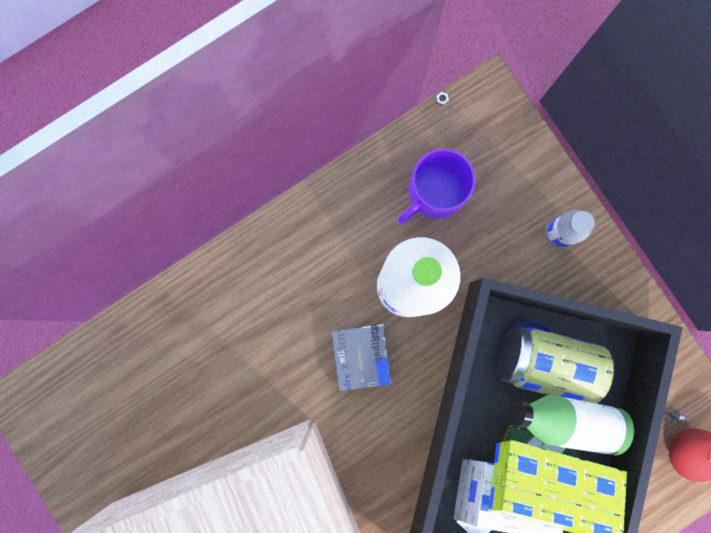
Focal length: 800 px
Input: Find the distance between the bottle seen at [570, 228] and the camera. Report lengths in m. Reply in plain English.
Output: Close to 1.036 m.
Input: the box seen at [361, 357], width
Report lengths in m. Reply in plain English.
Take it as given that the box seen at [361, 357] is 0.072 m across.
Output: 0.072 m
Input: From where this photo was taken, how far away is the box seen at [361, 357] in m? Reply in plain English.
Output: That's 1.092 m.
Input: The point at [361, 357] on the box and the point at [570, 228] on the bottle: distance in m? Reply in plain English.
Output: It comes to 0.327 m.
